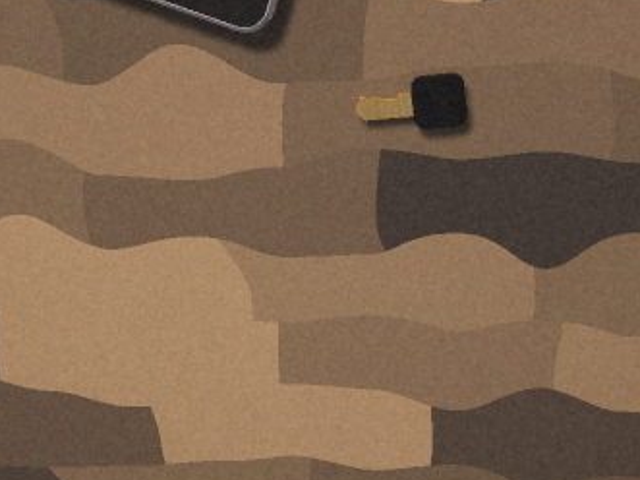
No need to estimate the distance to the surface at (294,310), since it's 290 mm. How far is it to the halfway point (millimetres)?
145 millimetres
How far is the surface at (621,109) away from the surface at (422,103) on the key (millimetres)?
54 millimetres
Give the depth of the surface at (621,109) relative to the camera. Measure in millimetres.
252 millimetres
